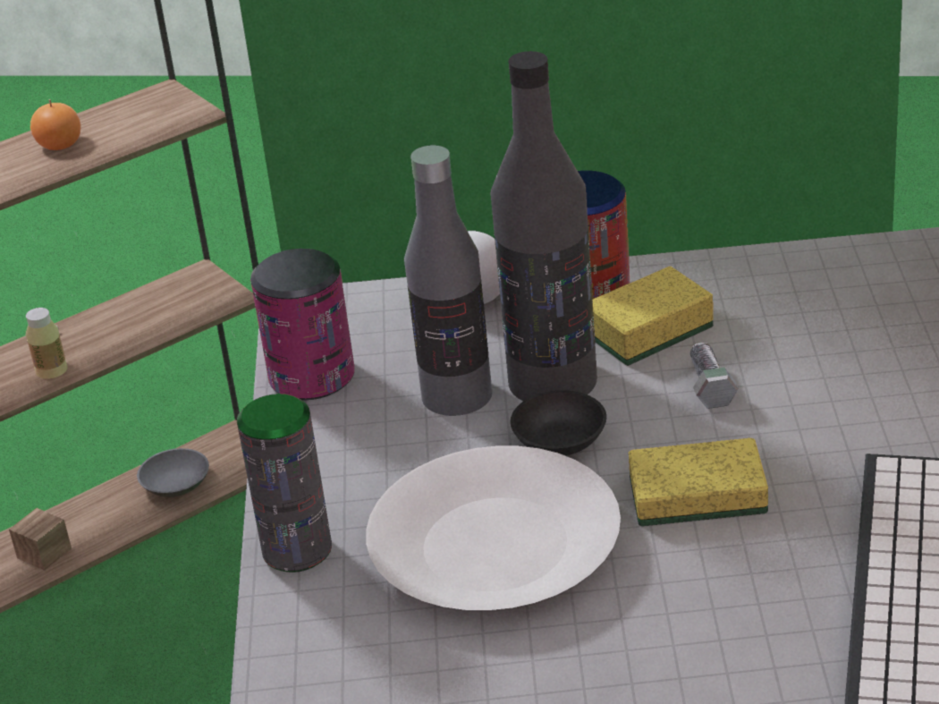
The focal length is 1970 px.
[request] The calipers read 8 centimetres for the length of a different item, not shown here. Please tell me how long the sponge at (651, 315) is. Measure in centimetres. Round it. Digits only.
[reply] 11
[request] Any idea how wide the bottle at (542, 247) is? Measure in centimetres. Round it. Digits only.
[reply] 7
